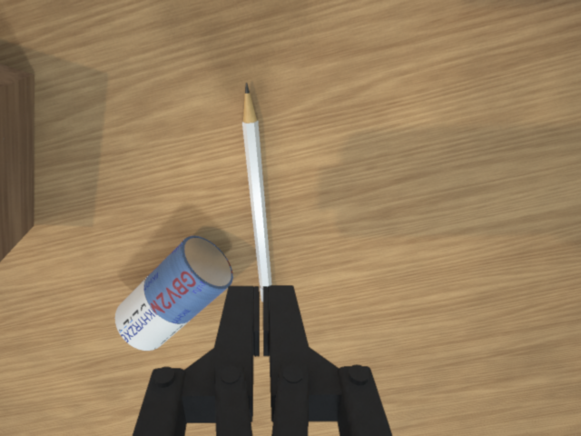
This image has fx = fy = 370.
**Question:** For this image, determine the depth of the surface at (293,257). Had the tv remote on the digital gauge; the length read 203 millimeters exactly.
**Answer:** 207 millimeters.

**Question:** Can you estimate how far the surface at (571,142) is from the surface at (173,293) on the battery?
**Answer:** 202 millimeters.

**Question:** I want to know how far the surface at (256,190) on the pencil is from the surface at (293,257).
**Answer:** 51 millimeters.

